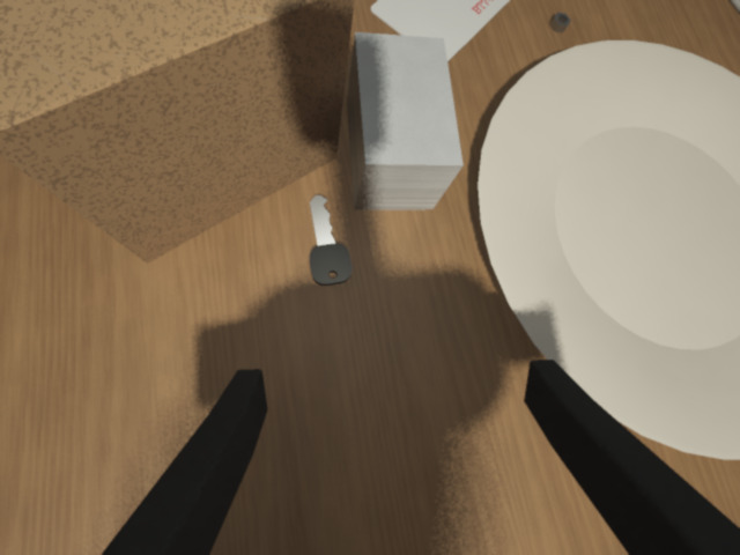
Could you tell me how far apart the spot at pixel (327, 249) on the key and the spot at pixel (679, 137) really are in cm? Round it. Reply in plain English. ~21 centimeters
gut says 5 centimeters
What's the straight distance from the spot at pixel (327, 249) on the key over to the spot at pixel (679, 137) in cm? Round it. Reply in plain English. Around 21 centimeters, point to point.
